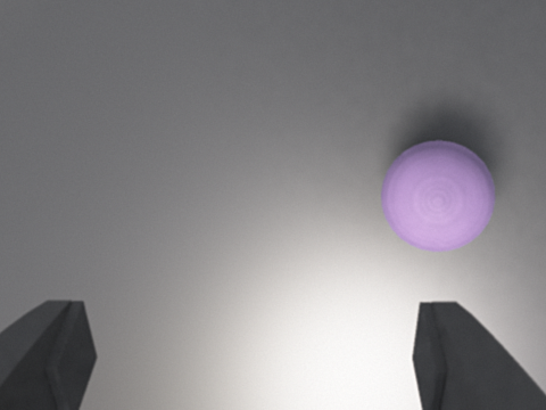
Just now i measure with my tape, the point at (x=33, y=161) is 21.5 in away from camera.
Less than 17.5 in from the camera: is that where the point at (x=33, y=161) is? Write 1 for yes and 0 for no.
0

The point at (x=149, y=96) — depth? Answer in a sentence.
The camera is separated from the point at (x=149, y=96) by 20.3 in.

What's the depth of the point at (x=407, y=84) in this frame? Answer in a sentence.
Relative to the camera, the point at (x=407, y=84) sits at a depth of 18.5 in.

